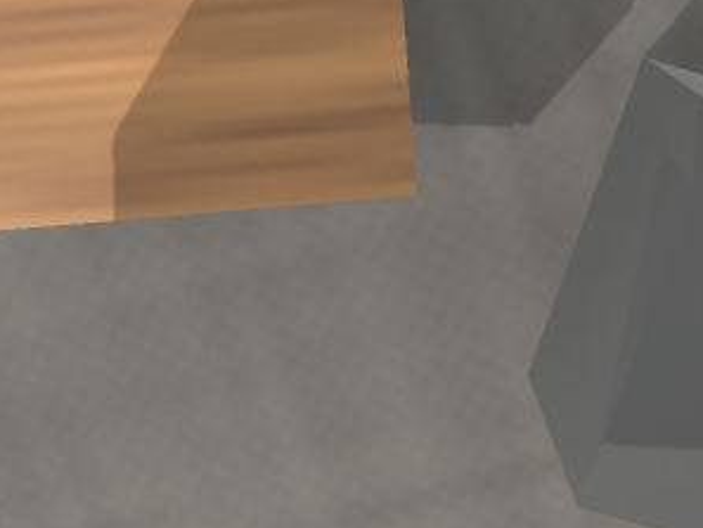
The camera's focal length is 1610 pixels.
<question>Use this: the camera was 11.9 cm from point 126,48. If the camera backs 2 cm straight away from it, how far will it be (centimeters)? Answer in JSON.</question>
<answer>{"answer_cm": 13.9}</answer>
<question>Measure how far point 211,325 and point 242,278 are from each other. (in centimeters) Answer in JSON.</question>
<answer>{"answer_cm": 0.6}</answer>
